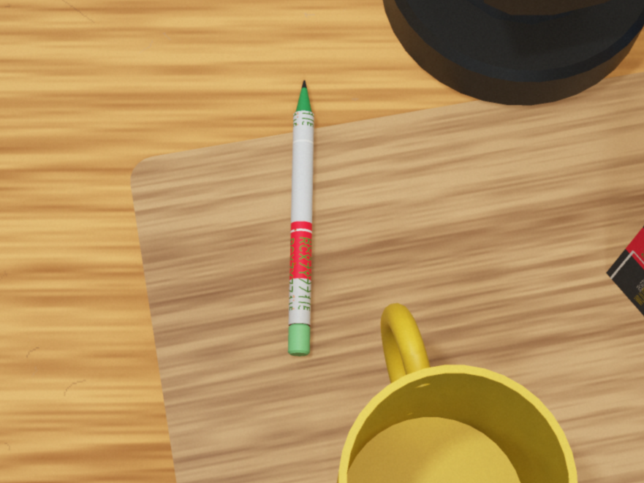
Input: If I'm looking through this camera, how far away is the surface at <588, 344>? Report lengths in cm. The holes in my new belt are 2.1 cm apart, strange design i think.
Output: ~58.5 cm
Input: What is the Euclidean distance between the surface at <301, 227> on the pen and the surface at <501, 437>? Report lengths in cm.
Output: ~13.1 cm
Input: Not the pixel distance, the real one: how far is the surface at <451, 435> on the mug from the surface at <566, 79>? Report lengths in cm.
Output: ~17.2 cm
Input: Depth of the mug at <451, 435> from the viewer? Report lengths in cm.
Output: ~56.8 cm
